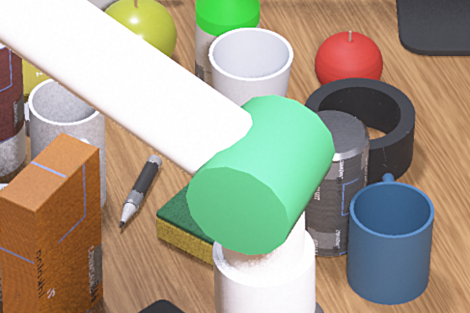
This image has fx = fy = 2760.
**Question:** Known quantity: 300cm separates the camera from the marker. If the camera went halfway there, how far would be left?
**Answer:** 150cm.

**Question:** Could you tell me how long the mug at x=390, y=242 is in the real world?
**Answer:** 13cm.

